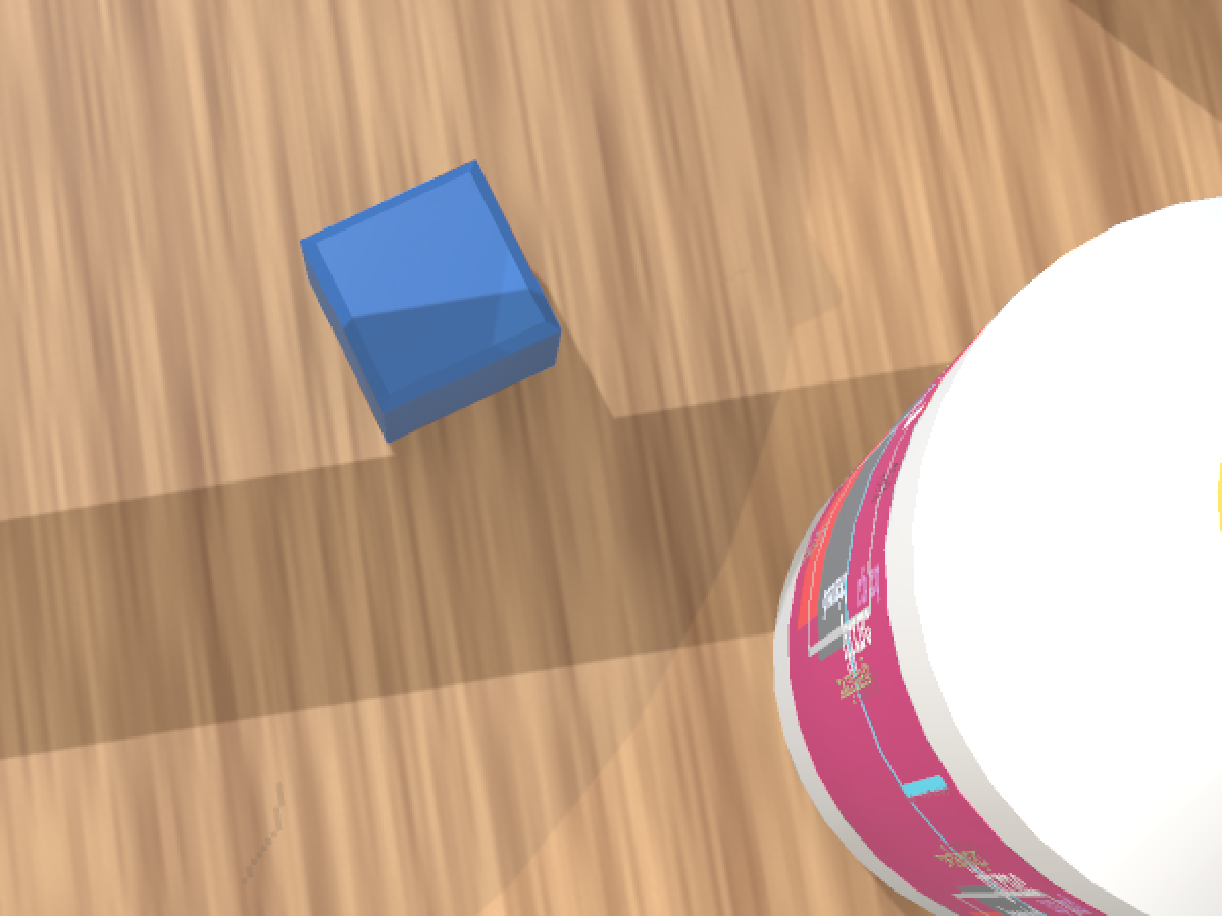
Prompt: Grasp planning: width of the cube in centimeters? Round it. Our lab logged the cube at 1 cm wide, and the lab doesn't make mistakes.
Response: 1 cm

